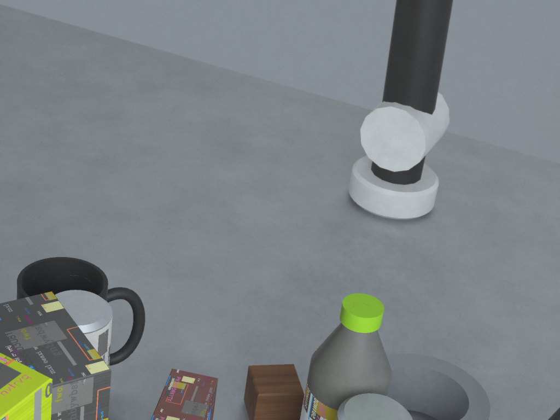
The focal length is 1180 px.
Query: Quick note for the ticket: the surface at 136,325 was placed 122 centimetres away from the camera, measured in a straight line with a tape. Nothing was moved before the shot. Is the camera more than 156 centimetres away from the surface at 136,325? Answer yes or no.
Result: No.
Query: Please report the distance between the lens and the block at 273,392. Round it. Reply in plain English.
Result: The distance between the lens and the block at 273,392 is 120 centimetres.
